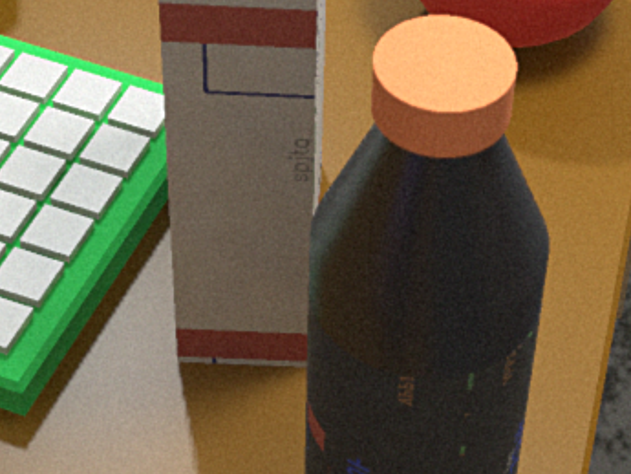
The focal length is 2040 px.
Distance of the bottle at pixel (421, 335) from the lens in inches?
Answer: 17.6
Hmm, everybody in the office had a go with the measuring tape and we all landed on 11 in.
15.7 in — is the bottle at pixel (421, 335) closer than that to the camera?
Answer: yes
